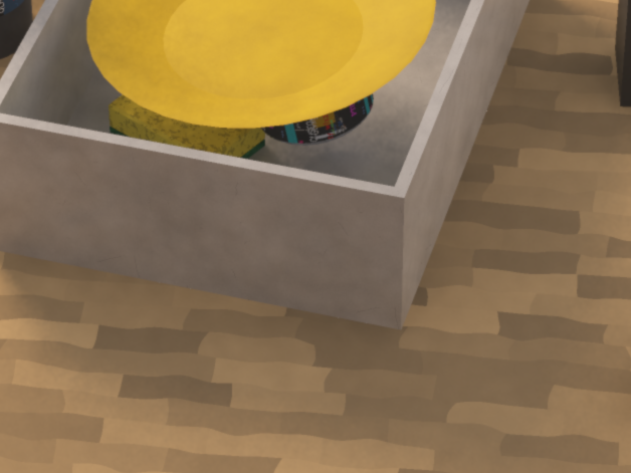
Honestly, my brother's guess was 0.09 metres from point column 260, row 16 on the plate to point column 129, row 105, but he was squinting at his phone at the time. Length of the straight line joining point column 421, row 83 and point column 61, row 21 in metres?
0.28
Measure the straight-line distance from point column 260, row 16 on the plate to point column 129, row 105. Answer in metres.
0.12
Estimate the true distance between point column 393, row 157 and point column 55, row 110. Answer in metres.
0.25
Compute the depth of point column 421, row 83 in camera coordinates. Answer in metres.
2.53
